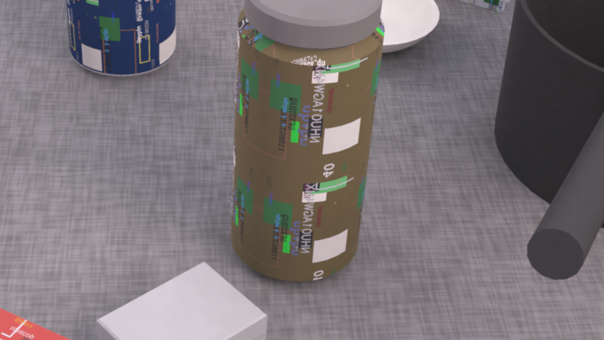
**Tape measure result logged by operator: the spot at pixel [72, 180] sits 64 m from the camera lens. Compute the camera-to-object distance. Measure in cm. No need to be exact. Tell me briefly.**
Roughly 64 cm. The 64 m figure must have the wrong number or unit.

